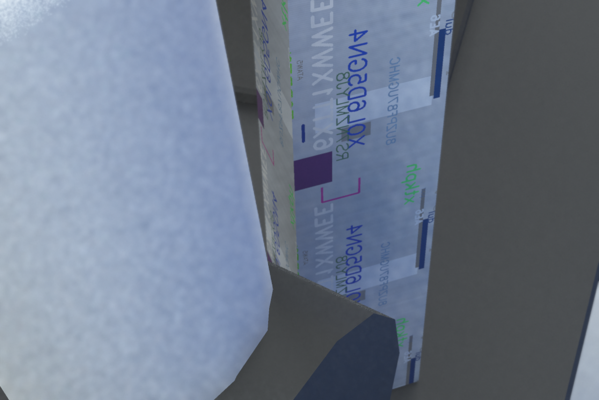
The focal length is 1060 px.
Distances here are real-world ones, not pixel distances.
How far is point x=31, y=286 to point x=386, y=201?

~16.8 centimeters

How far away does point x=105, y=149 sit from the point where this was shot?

~16.5 centimeters

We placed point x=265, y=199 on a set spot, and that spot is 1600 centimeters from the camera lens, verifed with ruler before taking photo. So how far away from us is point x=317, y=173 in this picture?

~31.5 centimeters

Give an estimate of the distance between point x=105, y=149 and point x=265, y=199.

~20.1 centimeters

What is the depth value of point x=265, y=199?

Roughly 36.4 centimeters. The 1600 centimeters figure must have the wrong number or unit.

